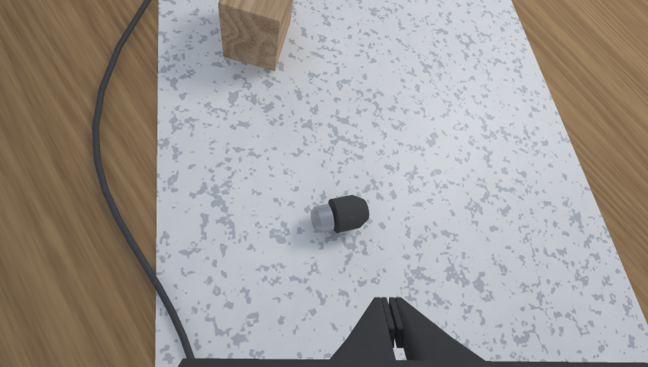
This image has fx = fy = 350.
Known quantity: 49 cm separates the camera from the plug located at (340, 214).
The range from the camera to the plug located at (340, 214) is 49 cm.
